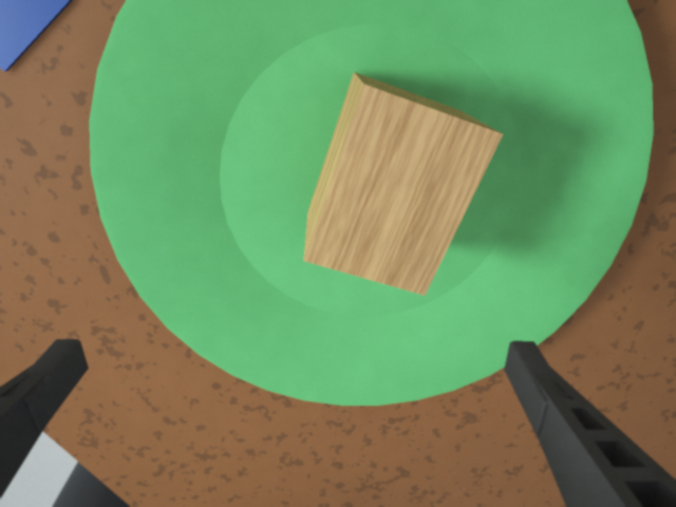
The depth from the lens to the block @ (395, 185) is 17 cm.
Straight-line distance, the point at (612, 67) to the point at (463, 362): 16.6 cm.
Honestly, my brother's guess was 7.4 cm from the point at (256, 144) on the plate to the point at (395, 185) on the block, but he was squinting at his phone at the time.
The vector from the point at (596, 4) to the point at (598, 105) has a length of 4.1 cm.
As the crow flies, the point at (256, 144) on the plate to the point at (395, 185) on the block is 8.1 cm.
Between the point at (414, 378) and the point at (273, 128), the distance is 16.2 cm.
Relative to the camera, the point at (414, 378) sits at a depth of 26.8 cm.
